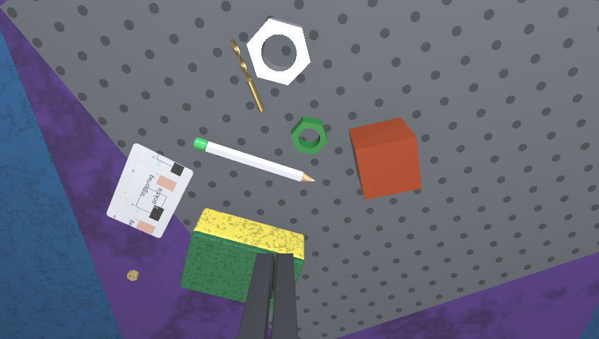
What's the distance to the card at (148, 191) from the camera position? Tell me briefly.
Roughly 0.3 m.
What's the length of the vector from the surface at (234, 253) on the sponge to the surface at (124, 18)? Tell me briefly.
Approximately 0.197 m.
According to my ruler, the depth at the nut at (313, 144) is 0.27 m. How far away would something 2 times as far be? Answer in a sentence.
It works out to 0.54 m.
